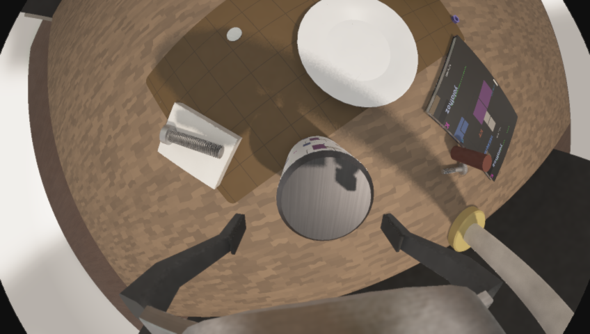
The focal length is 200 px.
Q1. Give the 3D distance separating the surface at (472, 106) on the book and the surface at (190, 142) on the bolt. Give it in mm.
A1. 395 mm or so.

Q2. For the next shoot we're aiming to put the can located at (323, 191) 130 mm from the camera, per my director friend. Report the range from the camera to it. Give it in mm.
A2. The can located at (323, 191) sits about 136 mm away.

